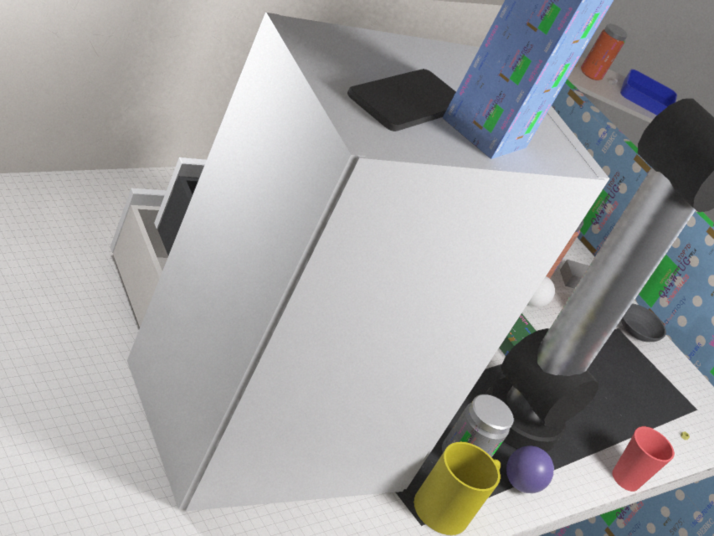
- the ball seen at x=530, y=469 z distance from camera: 1645 mm
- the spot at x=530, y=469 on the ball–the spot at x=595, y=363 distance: 413 mm
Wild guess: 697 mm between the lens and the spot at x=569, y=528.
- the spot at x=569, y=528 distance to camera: 2491 mm
